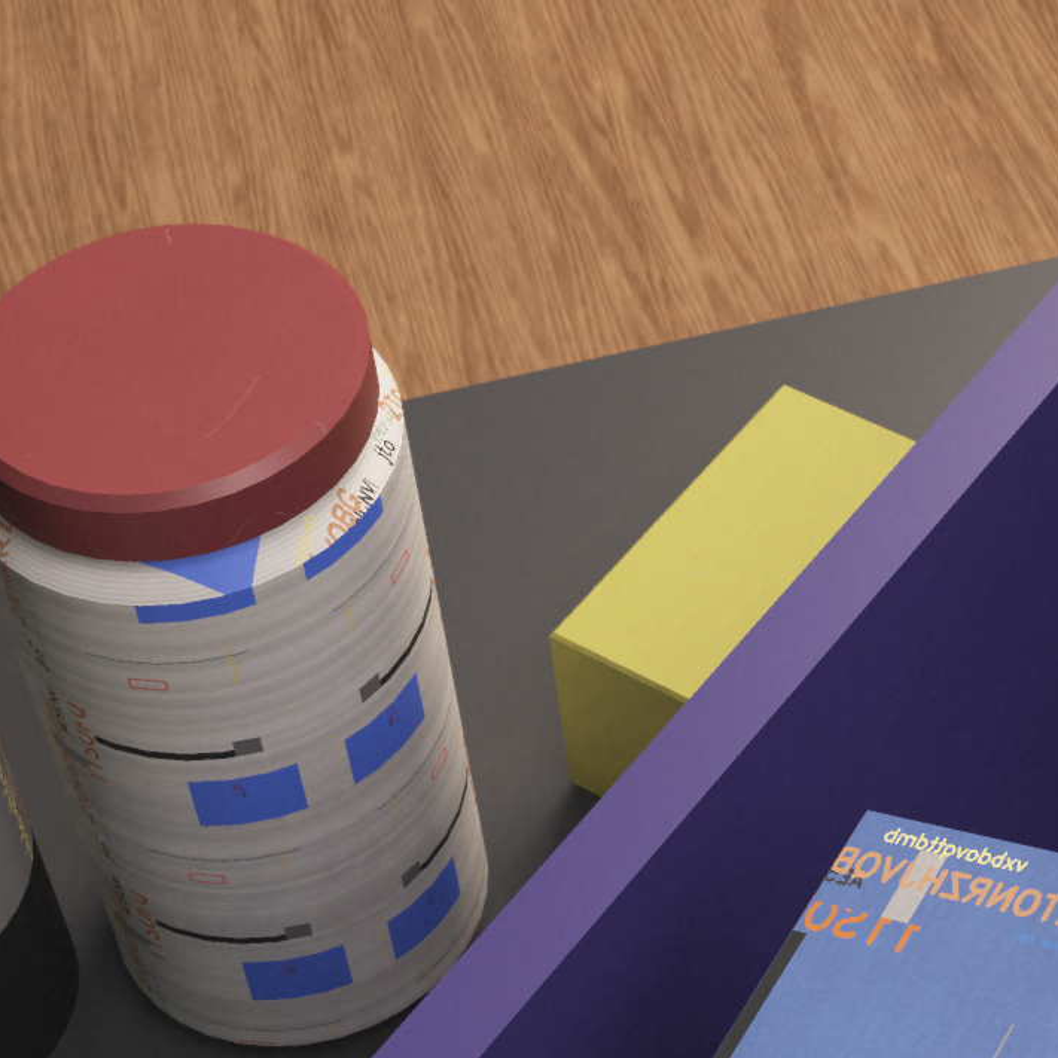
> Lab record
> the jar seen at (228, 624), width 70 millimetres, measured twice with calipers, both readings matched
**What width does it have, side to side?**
70 millimetres

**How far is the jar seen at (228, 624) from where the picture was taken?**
476 millimetres

